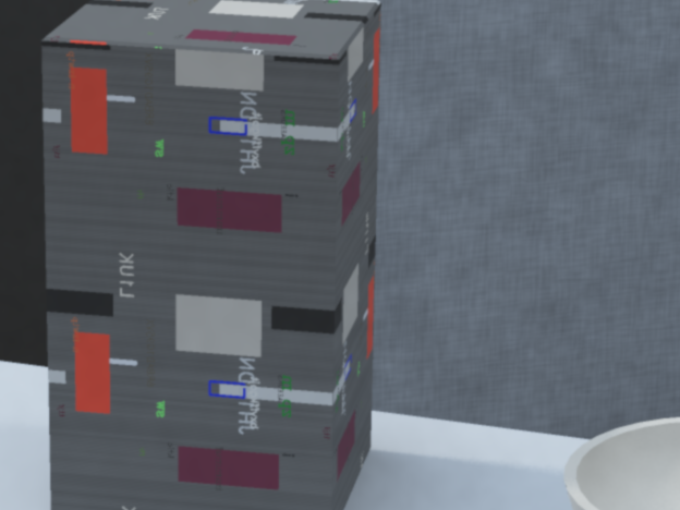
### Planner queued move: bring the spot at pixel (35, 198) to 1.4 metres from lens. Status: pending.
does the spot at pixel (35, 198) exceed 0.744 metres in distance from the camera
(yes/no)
Yes.

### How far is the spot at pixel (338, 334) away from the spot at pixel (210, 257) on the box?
0.036 metres

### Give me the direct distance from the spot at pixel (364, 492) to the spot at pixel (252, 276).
About 0.079 metres apart.

